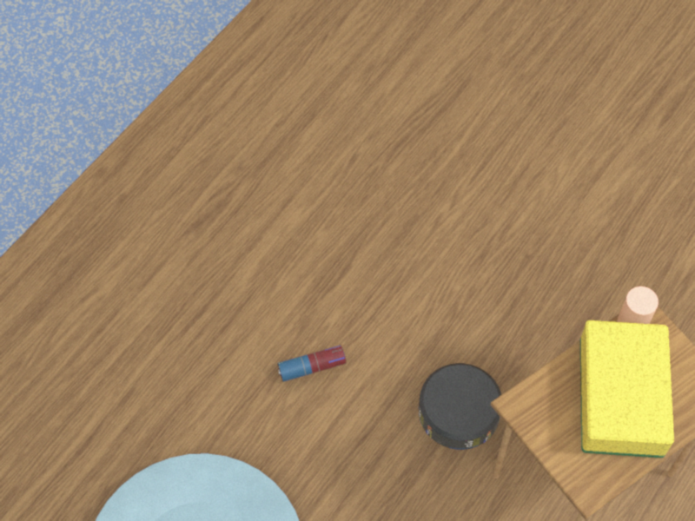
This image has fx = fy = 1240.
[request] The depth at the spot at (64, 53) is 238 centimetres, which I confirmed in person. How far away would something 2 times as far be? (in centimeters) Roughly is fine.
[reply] 476 centimetres
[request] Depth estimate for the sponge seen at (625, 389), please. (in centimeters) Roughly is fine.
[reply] 98 centimetres
